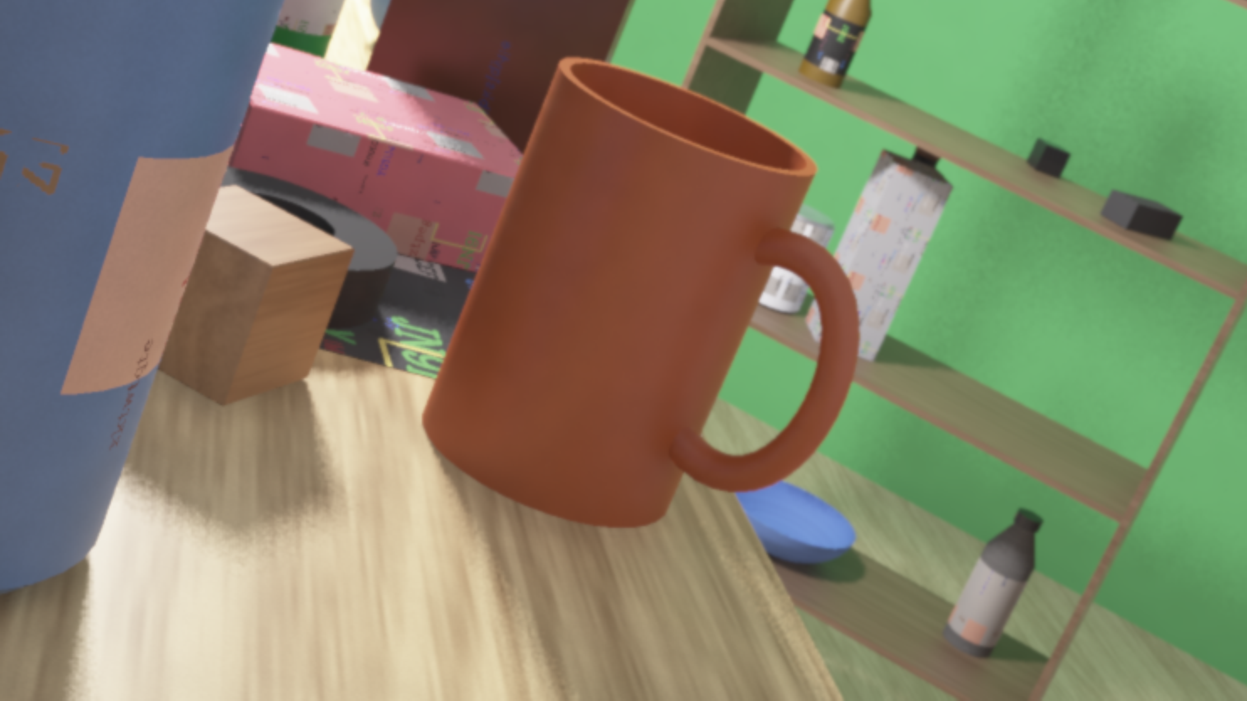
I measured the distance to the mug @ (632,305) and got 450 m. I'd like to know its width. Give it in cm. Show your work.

450 m can't be right, so I'll go by the picture.
Depth ≈ 45.4 cm
Endpoints: (486, 250), (847, 392)
Span in pixels = sqrt((847 - 486)^2 + (392 - 250)^2) = 388 px
Focal length ≈ 1790 px
Actual span = depth * span in pixels / focal length = 45.4 * 388 / 1790 = 9.8 cm
